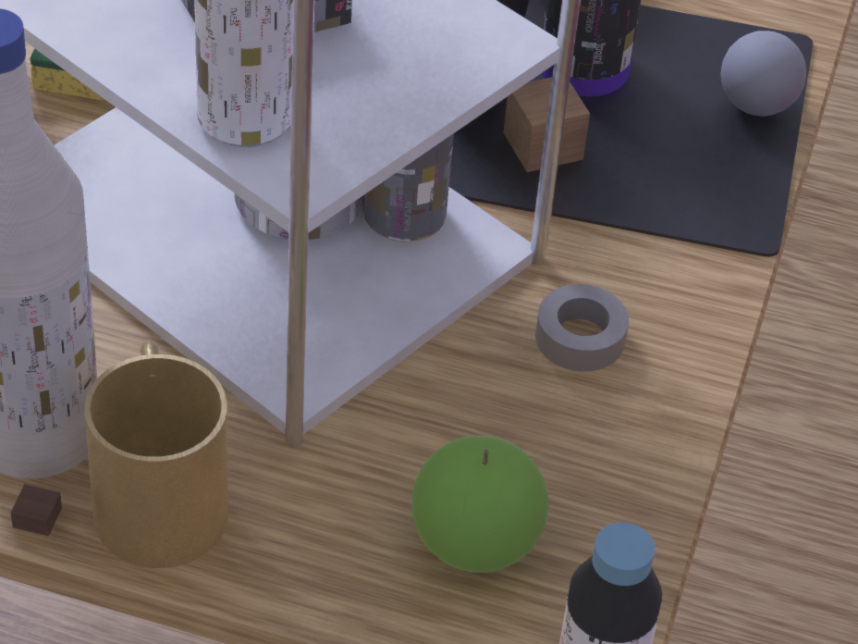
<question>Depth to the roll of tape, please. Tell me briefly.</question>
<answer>About 1368 mm.</answer>
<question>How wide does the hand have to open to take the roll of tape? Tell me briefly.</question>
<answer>Close to 54 mm.</answer>
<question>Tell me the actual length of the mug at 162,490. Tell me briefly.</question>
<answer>It's 126 mm long.</answer>
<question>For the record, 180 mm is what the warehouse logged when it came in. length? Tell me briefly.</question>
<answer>180 mm.</answer>
